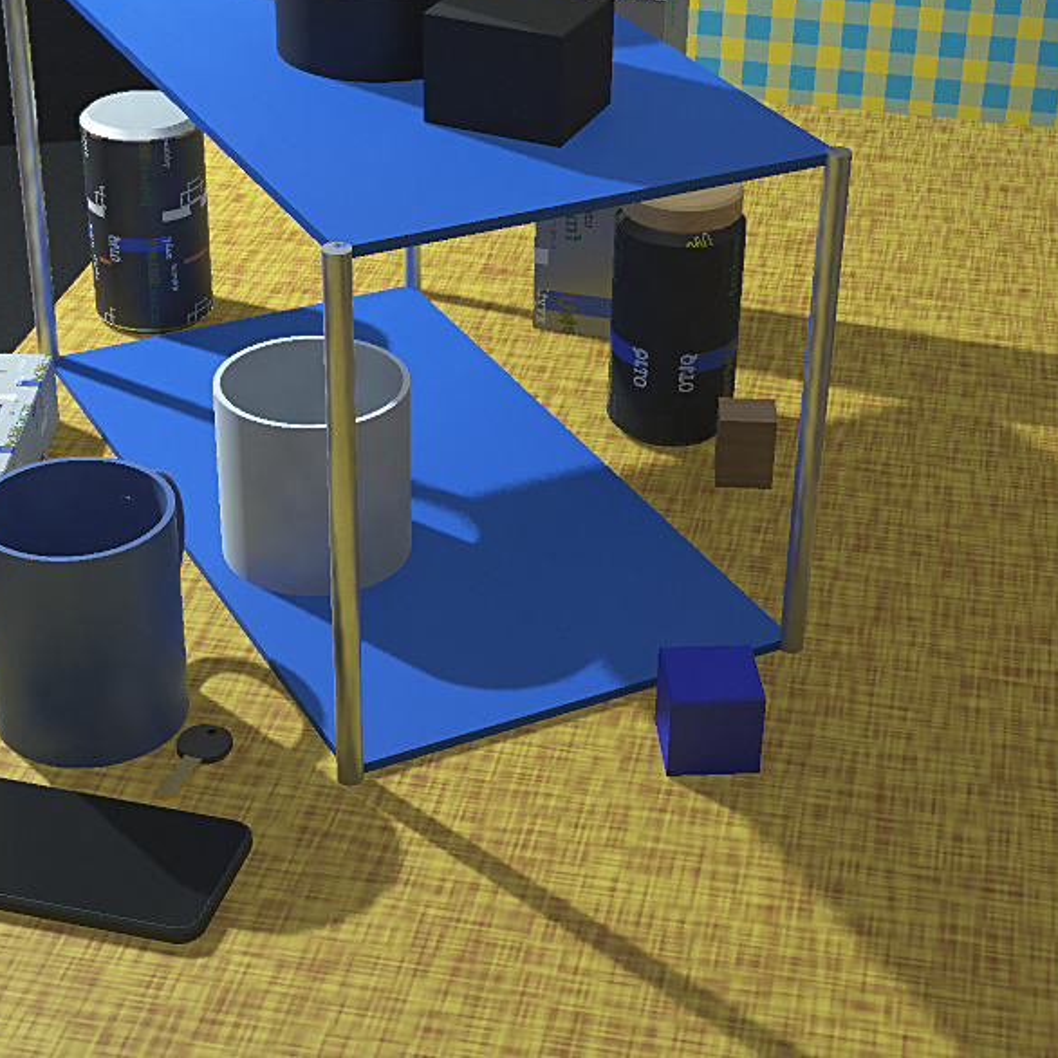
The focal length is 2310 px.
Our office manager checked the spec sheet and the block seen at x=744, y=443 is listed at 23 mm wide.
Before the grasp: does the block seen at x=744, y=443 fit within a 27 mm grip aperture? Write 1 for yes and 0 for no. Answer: 1
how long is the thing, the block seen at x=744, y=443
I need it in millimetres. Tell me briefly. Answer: The longest visible dimension of the block seen at x=744, y=443 is 34 mm.
